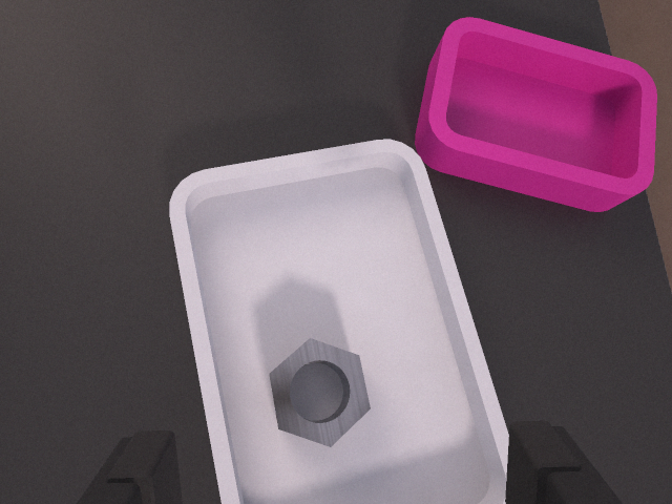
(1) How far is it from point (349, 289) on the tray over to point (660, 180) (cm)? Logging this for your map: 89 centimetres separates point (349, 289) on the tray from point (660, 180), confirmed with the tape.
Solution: 89
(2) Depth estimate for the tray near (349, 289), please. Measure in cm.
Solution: 27.4
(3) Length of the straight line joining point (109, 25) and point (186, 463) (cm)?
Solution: 25.1
